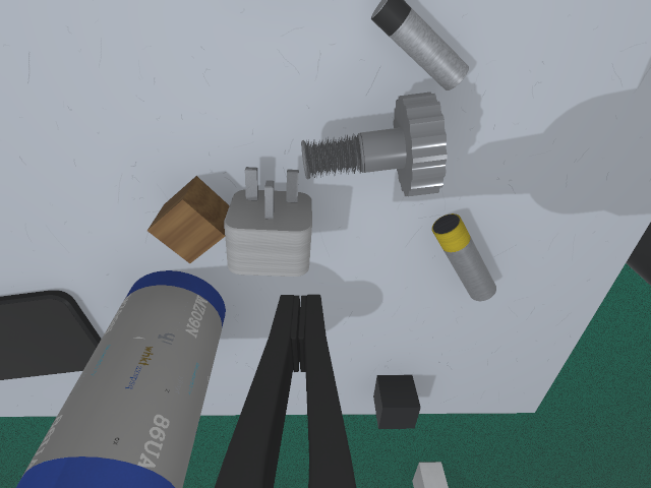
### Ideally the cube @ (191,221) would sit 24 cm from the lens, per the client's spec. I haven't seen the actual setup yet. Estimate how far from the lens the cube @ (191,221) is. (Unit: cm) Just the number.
20.2

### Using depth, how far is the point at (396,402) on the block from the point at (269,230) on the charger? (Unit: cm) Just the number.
19.6

